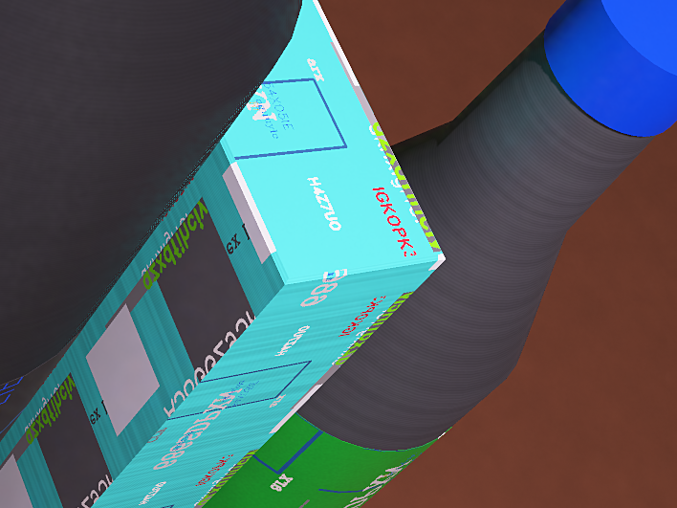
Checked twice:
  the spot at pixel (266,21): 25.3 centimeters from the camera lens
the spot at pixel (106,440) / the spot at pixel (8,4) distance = 15.7 centimeters.
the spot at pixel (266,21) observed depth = 25.3 centimeters.
